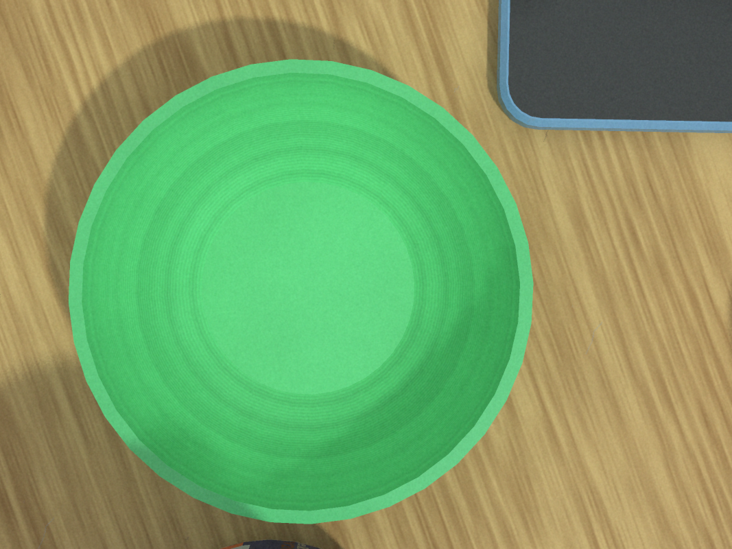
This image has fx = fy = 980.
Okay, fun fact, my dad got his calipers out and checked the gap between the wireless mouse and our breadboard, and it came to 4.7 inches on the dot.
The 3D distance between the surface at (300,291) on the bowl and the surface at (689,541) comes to 4.8 inches.
